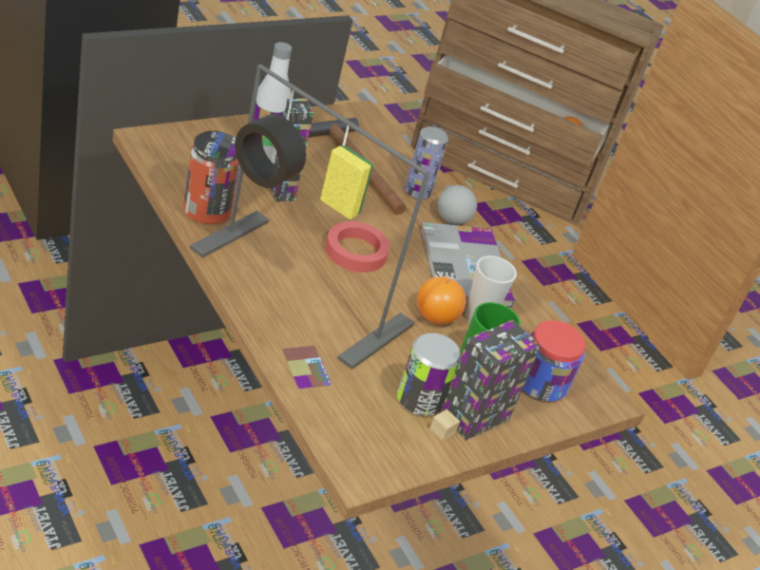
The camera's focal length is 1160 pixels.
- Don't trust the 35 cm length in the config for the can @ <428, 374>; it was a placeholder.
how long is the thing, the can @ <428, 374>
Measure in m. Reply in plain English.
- I'd put the can @ <428, 374> at 0.13 meters.
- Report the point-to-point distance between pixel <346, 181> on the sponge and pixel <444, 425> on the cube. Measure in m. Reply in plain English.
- Close to 0.39 meters.
